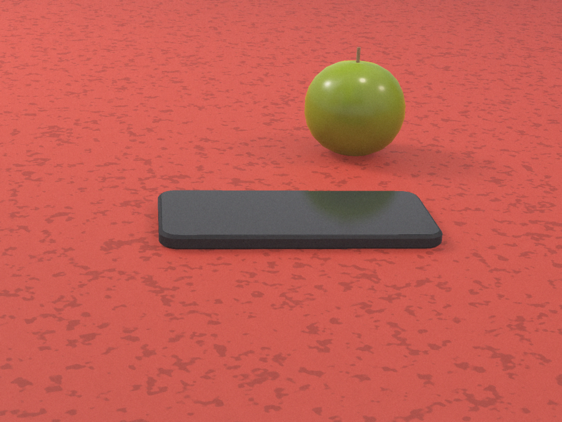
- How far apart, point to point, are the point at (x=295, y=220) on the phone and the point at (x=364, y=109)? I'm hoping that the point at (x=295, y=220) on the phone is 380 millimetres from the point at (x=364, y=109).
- The 3D distance between the point at (x=295, y=220) on the phone and the point at (x=364, y=109) comes to 138 millimetres.
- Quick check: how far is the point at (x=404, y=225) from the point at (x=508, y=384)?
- Straight-line distance, the point at (x=404, y=225) to the point at (x=508, y=384): 166 millimetres.
